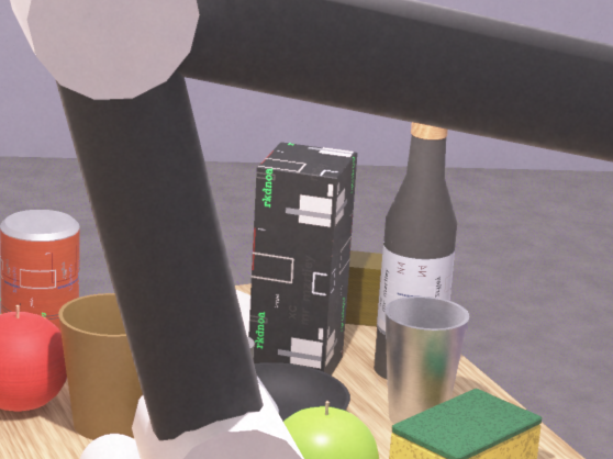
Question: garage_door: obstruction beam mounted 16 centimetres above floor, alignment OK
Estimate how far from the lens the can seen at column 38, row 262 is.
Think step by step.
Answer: Actual size ≈ 6.4 cm
Opposite edges: (0, 270), (78, 270)
Apparent size = 78 - 0 = 78 px
Focal length ≈ 1790 px
Depth = focal length * actual size / apparent size = 1790 * 6.4 / 78 = 146.9 cm
